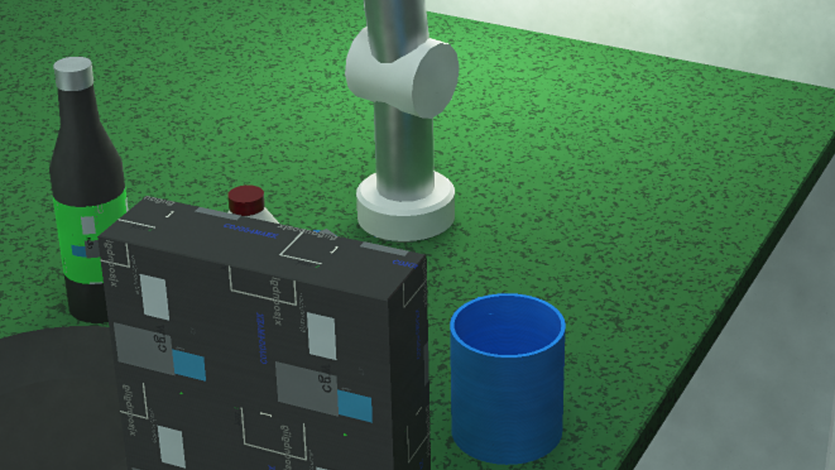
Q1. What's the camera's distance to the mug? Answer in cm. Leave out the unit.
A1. 123.3

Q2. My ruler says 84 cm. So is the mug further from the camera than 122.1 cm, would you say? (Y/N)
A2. N

